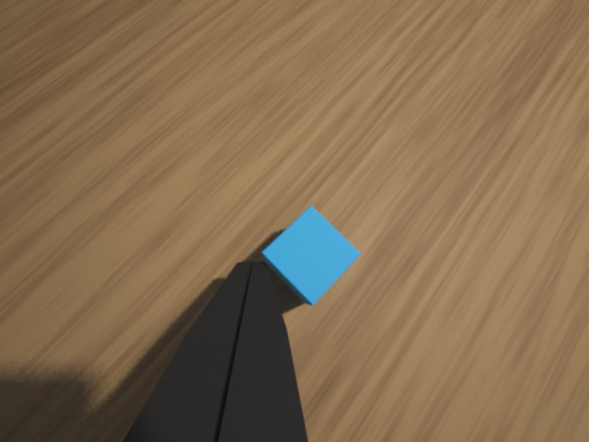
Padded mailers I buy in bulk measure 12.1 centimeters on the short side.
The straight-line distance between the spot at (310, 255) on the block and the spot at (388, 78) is 17.9 centimeters.
